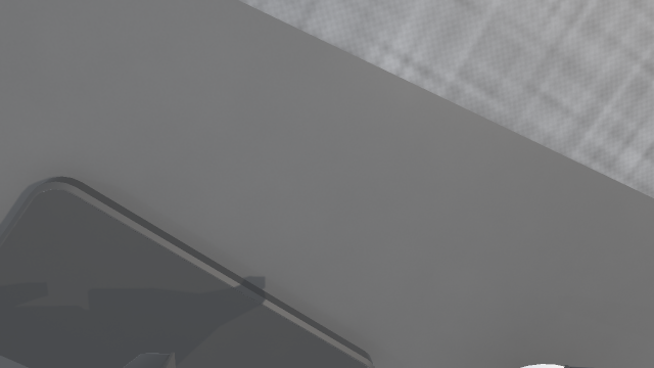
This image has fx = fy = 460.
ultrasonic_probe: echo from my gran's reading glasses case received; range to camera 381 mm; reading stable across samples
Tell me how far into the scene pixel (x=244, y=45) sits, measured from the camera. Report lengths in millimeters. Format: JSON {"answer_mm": 147}
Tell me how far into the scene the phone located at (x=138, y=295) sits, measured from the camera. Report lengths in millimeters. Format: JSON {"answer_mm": 163}
